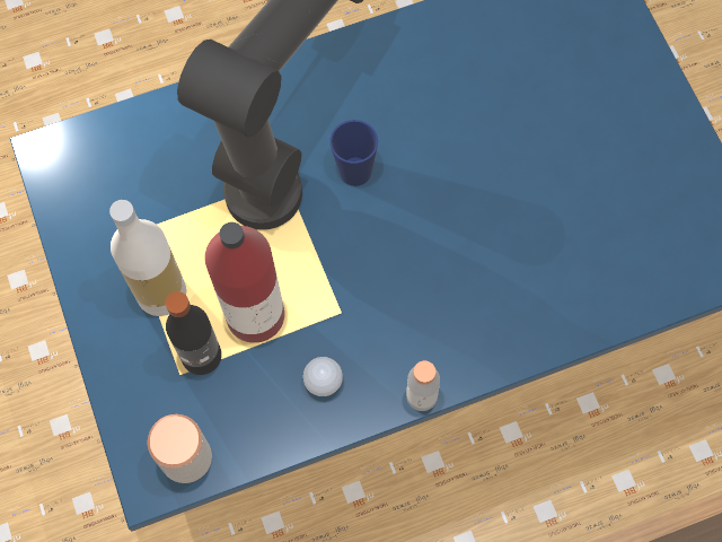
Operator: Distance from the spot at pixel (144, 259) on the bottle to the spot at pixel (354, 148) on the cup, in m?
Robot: 0.41
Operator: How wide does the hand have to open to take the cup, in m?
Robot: 0.06
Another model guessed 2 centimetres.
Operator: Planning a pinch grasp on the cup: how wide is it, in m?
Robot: 0.06
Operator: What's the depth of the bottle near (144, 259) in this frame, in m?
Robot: 1.64
